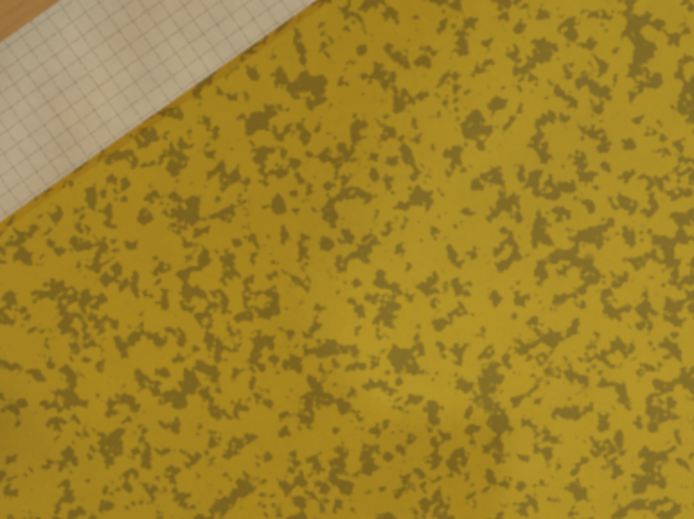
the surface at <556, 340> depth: 7.7 in.
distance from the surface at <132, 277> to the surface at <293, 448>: 1.7 in.
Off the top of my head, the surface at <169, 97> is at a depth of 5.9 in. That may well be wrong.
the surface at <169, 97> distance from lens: 40.3 in.
